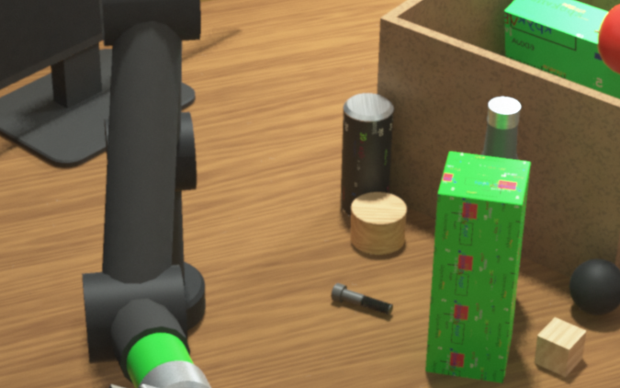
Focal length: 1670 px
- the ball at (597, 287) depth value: 1.66 m
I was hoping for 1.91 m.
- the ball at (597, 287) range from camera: 1.66 m
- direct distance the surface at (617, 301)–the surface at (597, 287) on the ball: 0.03 m
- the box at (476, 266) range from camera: 1.53 m
